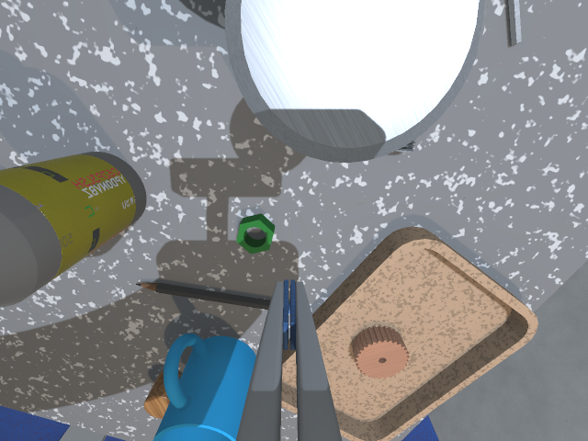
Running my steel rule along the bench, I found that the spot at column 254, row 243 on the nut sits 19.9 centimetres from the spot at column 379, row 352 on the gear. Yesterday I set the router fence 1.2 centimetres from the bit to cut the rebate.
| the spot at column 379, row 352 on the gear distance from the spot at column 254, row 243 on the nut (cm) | 19.9 |
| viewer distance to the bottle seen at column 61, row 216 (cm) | 18.2 |
